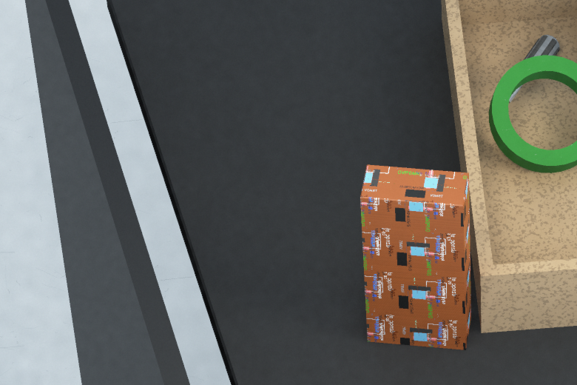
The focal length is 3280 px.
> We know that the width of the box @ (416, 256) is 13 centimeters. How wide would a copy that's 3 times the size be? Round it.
39 centimeters
